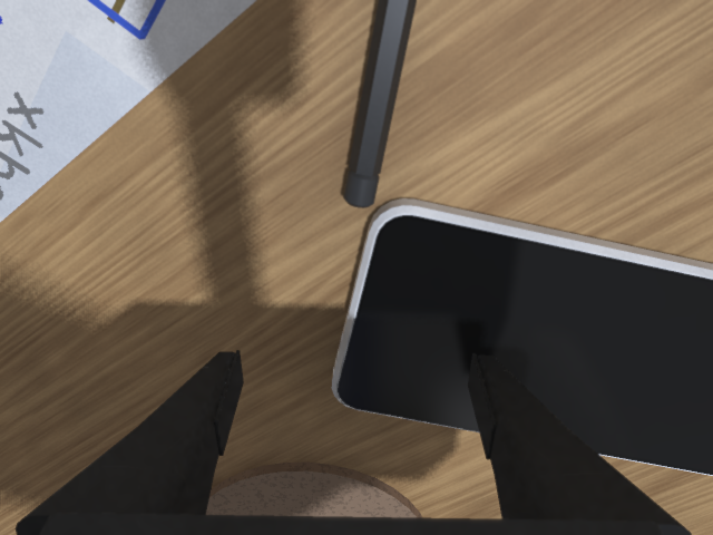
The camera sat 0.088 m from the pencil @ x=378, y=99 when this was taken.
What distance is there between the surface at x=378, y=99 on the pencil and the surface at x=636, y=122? Going straight from the surface at x=378, y=99 on the pencil to the surface at x=636, y=122 covers 0.046 m.
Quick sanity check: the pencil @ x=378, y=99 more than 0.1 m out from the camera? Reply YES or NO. NO
